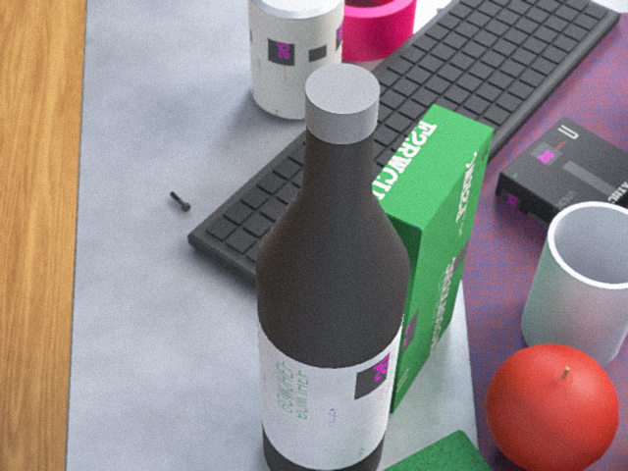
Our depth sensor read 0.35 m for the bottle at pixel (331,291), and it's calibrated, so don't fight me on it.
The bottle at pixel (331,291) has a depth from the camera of 0.35 m.
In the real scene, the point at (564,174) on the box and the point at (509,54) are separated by 0.115 m, point to point.
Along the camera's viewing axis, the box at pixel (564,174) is 0.574 m out.
